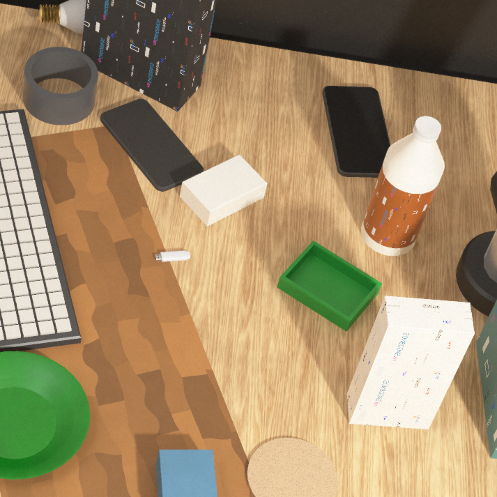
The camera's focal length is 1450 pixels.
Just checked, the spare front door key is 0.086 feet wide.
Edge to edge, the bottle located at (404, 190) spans 0.2 feet.
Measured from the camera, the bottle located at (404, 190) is 5.5 feet away.
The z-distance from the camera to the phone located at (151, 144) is 6 feet.
